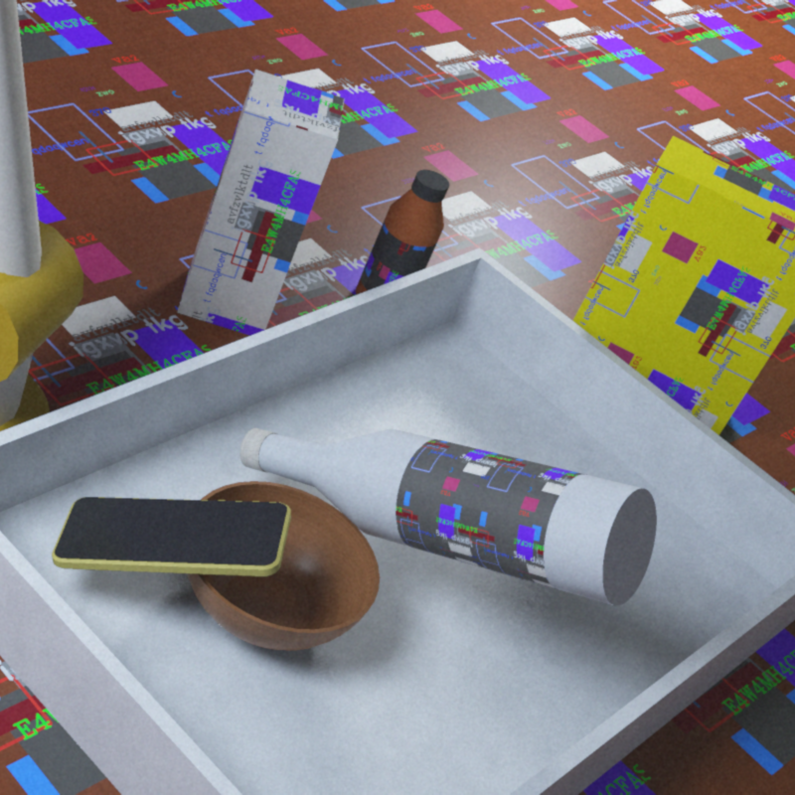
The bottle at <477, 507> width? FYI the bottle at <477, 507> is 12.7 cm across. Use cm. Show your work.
Physical size: about 12.7 cm, as given
No estimate is needed, so the answer is 12.7 cm.
